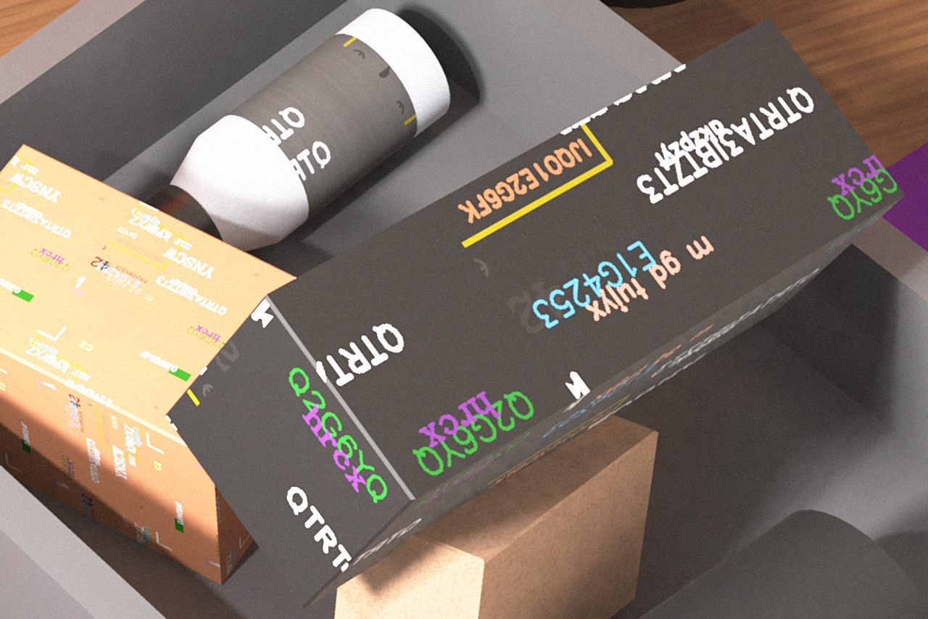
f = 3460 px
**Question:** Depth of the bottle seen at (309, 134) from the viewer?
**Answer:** 42.9 inches.

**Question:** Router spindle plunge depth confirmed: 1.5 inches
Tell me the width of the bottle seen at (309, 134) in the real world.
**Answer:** Roughly 1.6 inches.

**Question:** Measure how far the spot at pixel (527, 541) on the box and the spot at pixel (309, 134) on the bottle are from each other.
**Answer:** Just about 7.7 inches.

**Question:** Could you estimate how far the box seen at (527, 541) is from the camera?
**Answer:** It's roughly 37.4 inches from the lens.

